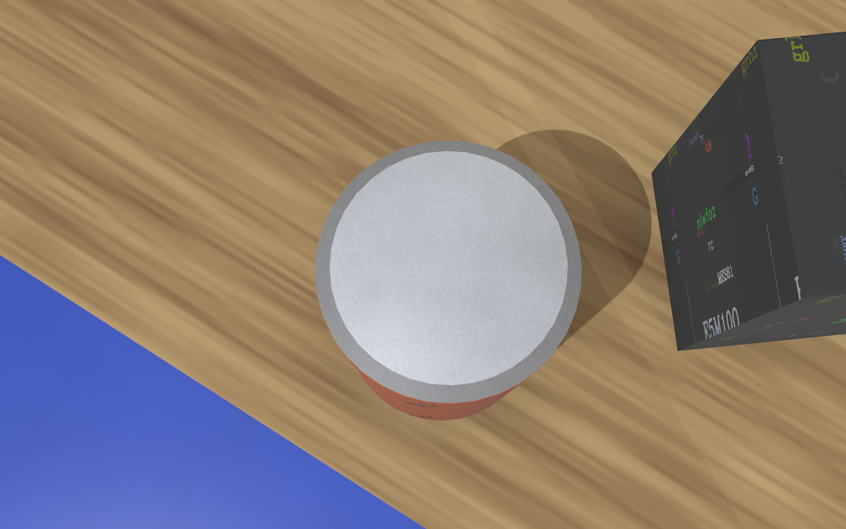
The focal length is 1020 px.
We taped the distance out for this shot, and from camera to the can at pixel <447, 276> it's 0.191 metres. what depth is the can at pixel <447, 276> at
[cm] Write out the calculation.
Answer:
Distance = 19.1 cm (given)
So the depth is 19.1 cm.
